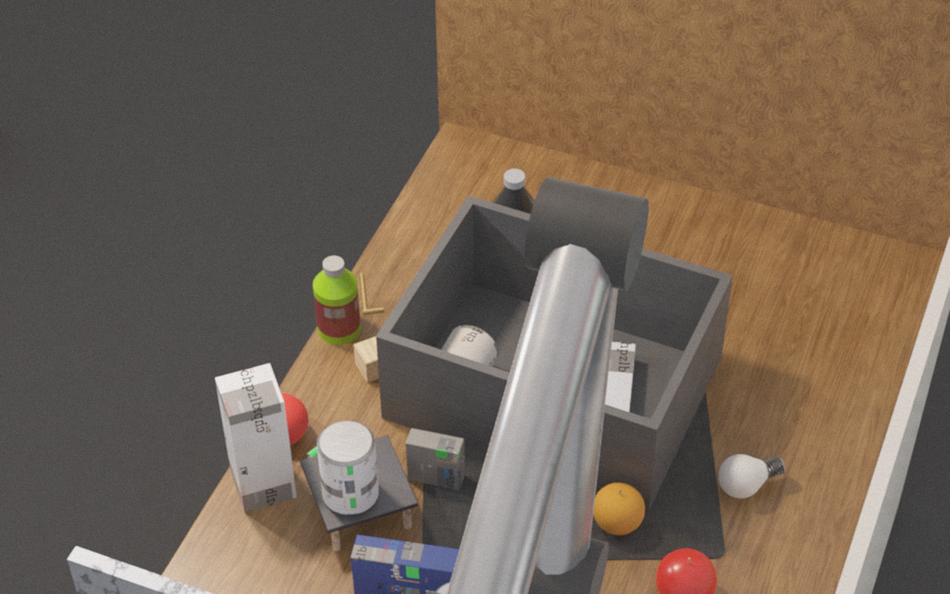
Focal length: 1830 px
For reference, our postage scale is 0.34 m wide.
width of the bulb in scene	0.05 m
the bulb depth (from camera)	2.44 m
